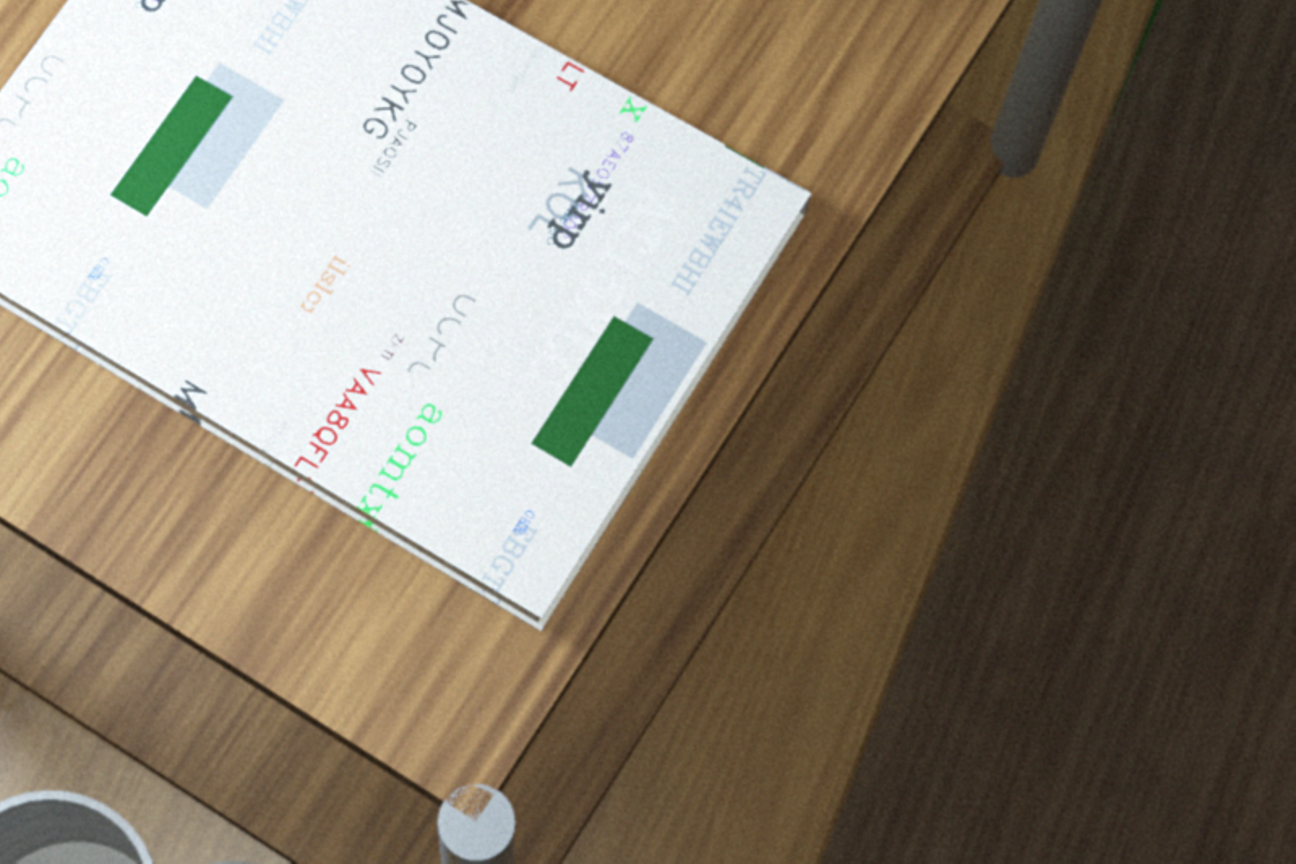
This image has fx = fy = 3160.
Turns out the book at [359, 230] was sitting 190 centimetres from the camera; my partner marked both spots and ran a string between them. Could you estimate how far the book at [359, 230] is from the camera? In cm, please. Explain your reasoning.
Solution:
Distance from the camera = 190.0 cm (as stated)
So the depth is 190.0 cm.
